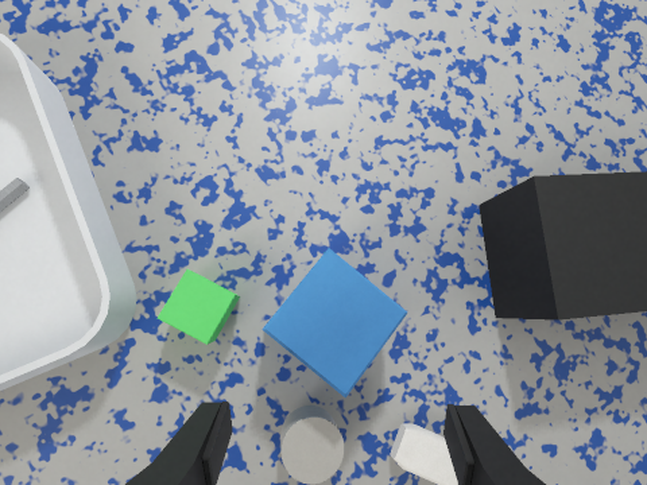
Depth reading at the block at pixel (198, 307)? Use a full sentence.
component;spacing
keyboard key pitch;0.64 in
The scene depth at the block at pixel (198, 307) is 6.9 in.

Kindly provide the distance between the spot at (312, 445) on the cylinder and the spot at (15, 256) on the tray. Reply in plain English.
Straight-line distance, the spot at (312, 445) on the cylinder to the spot at (15, 256) on the tray: 6.3 in.

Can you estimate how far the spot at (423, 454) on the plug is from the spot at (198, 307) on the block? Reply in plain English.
Straight-line distance, the spot at (198, 307) on the block to the spot at (423, 454) on the plug: 4.9 in.

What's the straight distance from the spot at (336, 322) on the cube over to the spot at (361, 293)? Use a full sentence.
The spot at (336, 322) on the cube and the spot at (361, 293) are 0.6 in apart.

